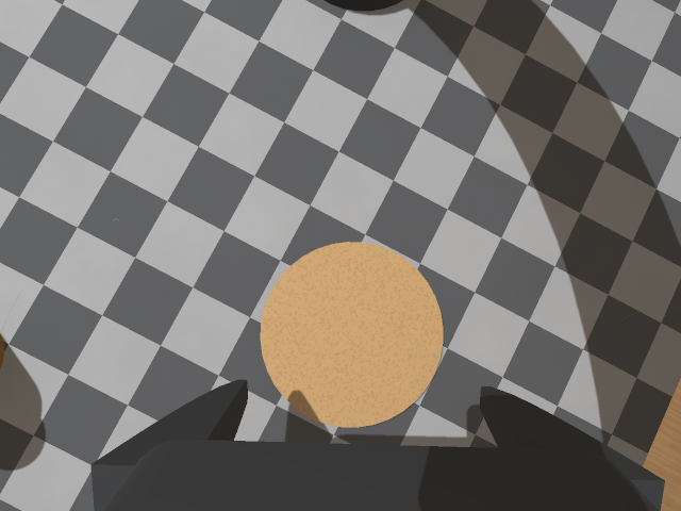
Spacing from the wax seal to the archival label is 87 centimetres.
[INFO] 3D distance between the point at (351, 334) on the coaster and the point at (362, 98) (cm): 13
